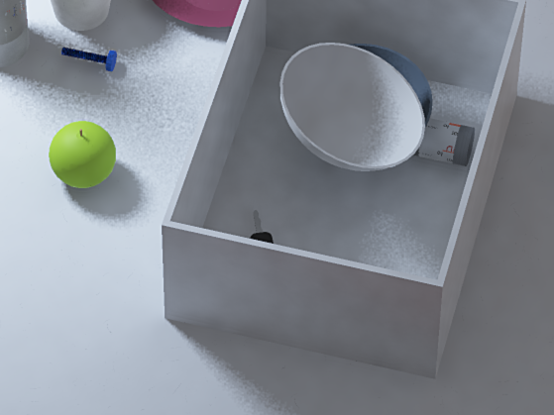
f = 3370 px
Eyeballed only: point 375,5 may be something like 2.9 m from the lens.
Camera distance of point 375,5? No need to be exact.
3.8 m.
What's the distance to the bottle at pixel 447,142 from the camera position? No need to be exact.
3.7 m.
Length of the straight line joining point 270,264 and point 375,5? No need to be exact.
0.4 m.
